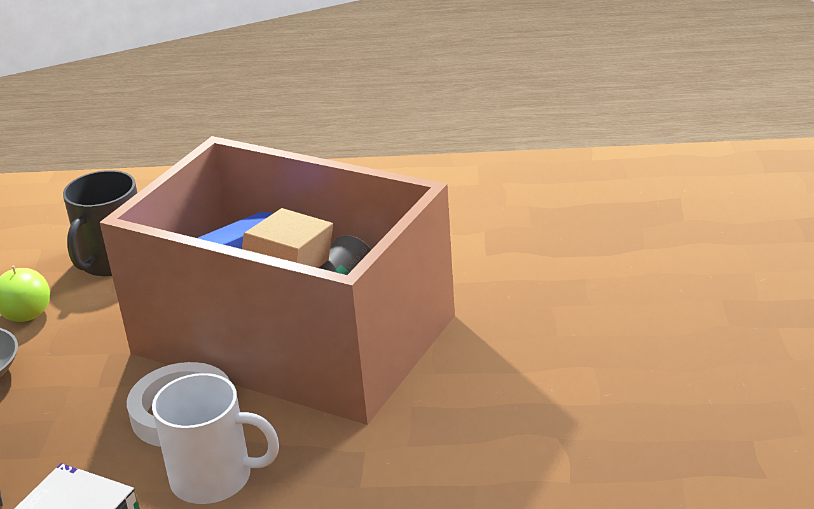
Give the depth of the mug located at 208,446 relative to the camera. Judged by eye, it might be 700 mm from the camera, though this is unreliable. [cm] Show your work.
True span: about 10.1 cm
Edges: (161, 448), (269, 423)
Span in pixels = sqrt((269 - 161)^2 + (448 - 423)^2) = 111 px
Focal length: about 1260 px
Distance from the camera = focal length * true span / span in pixels = 1260 * 10.1 / 111 = 114.6 cm
